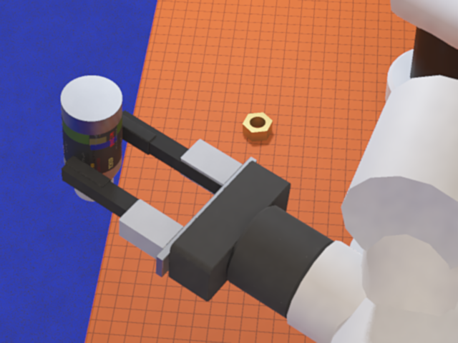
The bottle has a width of 4.2 cm.
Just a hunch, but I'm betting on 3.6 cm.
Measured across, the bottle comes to 4.2 cm.
